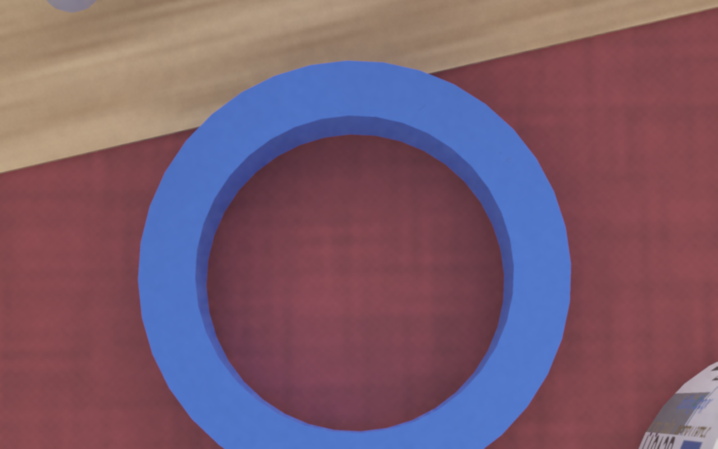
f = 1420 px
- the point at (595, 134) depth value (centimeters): 36.7
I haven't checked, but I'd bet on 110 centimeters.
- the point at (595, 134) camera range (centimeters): 36.7
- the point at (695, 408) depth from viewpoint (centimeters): 31.6
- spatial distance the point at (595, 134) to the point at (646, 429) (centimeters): 7.7
